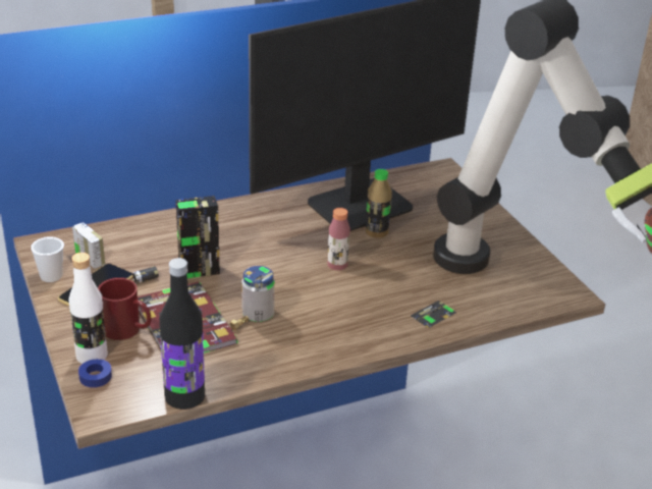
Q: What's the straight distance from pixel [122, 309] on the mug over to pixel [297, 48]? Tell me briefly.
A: 2.2 feet or so.
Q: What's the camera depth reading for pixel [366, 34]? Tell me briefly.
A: Roughly 7.4 feet from the viewpoint.
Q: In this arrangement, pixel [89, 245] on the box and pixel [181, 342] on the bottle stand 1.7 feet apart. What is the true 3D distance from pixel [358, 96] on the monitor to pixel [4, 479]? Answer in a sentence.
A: I get 5 feet.
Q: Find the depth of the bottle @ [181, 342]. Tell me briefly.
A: 5.9 feet.
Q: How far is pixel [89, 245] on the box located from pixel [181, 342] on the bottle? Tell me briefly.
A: Straight line: 1.7 feet.
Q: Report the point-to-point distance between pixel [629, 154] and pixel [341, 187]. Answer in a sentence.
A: I get 2.6 feet.
